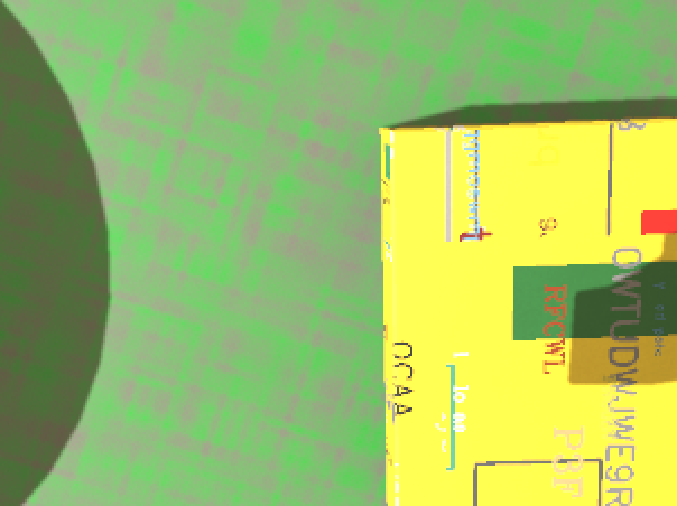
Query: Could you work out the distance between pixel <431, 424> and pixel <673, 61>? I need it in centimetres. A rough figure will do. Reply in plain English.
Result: Straight line: 10 centimeters.
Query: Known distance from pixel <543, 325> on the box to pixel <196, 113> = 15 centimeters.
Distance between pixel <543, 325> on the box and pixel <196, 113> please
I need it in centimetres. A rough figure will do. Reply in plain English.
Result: 15 centimeters
